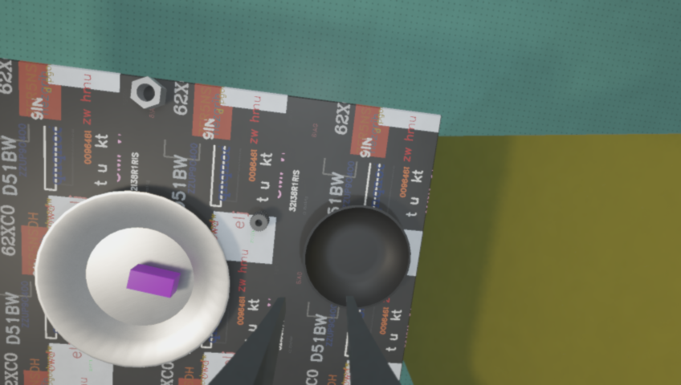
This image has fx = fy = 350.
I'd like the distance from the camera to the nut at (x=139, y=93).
16 inches
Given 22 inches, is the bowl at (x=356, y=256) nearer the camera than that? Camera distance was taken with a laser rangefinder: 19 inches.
yep
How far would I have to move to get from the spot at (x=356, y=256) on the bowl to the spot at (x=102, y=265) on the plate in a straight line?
13 inches
